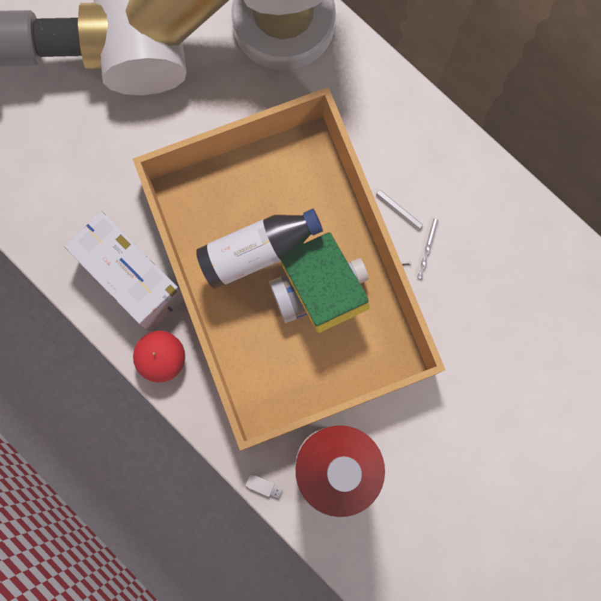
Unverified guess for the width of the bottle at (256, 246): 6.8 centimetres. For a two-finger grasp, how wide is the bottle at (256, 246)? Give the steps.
Distance ≈ 98.3 cm
Edges: (251, 225), (269, 265)
Size in the image = √((269 - 251)² + (265 - 225)²) = 44 px
Focal length ≈ 840 px
Physical size = distance × size in the image / focal length = 98.3 × 44 / 840 = 5.1 cm
